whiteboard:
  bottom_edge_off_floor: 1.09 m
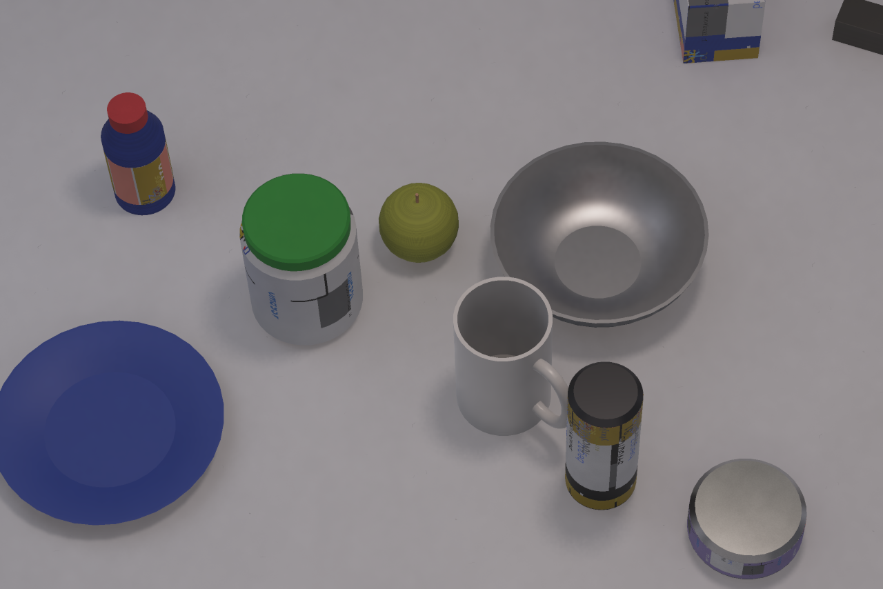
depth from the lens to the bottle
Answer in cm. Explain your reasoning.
True span ~ 4.8 cm
Edges: (106, 160), (167, 147)
Span in pixels = sqrt((167 - 106)**2 + (160 - 147)**2) = 62 px
Focal length ~ 2460 px
Distance = focal length * true span / span in pixels = 2460 * 4.8 / 62 = 190.5 cm
